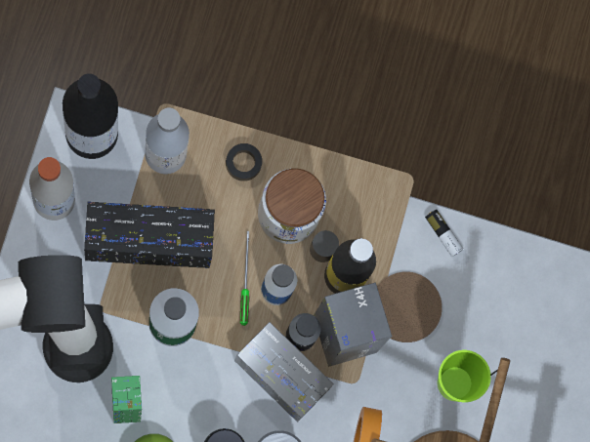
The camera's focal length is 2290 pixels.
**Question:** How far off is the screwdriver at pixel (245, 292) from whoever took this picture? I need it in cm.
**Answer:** 327 centimetres

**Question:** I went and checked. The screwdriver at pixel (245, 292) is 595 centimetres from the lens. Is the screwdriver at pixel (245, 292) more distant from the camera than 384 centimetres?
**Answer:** yep

